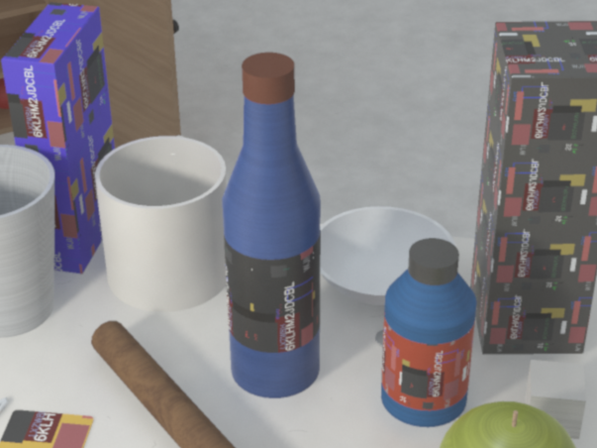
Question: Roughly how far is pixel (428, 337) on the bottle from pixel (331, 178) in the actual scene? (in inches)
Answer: 71 in

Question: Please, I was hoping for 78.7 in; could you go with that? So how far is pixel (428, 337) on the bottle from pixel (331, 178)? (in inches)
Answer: 71 in

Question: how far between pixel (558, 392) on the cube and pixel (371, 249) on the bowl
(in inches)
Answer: 8.4 in

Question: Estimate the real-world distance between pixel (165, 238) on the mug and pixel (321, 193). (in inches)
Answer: 65.4 in

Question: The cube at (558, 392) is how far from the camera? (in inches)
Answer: 30.6 in

